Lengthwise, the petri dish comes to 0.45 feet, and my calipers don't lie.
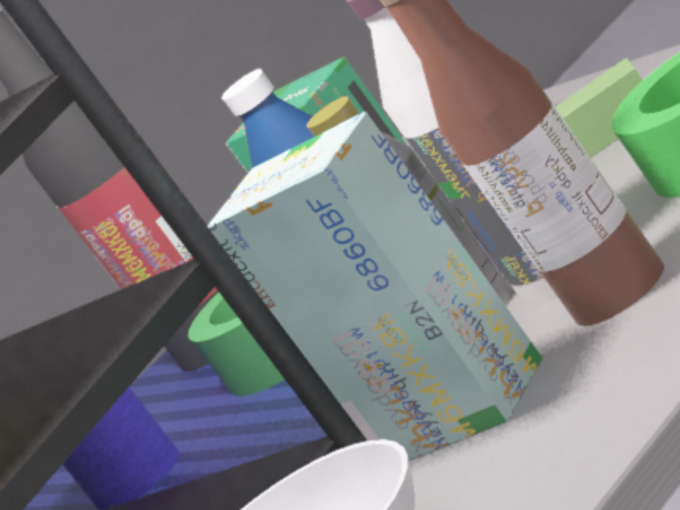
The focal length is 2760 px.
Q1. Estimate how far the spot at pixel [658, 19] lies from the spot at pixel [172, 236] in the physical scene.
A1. That's roughly 10.9 feet.

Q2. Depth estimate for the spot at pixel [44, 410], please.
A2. Roughly 4.9 feet from the viewpoint.

